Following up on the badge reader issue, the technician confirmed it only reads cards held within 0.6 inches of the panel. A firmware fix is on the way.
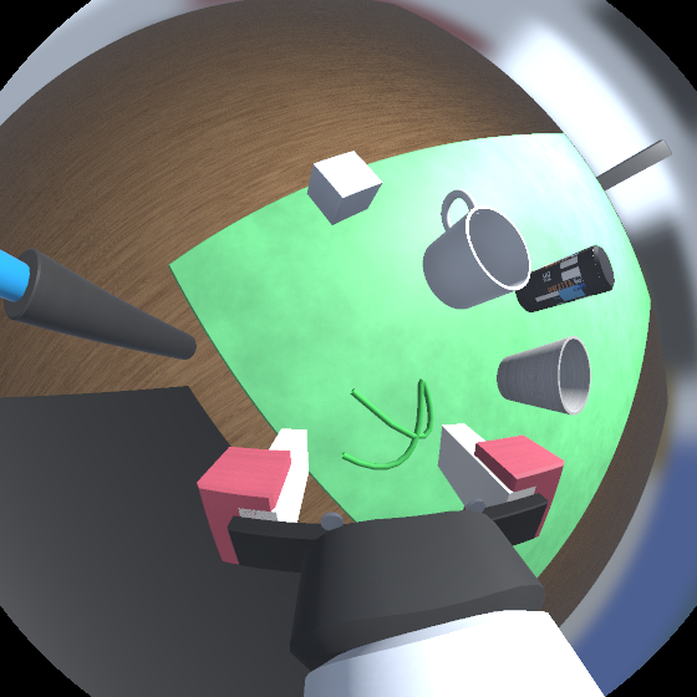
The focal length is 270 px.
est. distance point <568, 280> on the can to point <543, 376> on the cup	4.7 inches.
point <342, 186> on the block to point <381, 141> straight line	51.2 inches.
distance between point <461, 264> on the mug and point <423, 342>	3.4 inches.
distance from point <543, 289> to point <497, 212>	4.6 inches.
